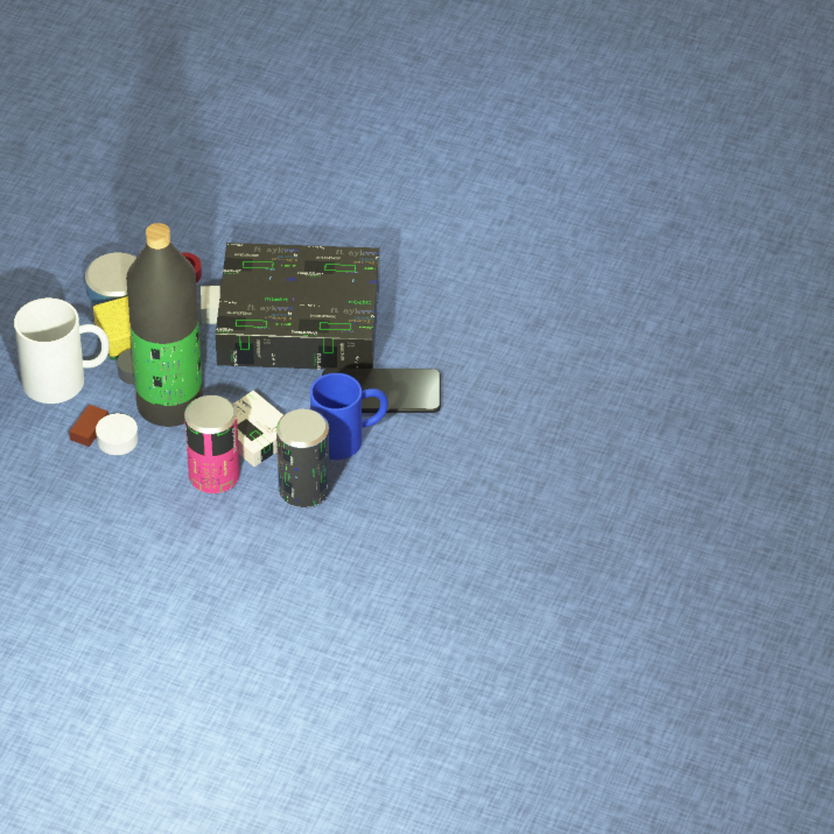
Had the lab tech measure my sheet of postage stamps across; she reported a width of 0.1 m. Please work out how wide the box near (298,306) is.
0.21 m

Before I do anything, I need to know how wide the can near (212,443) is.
0.06 m

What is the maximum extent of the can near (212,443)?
0.13 m

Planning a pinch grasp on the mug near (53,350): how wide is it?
0.12 m

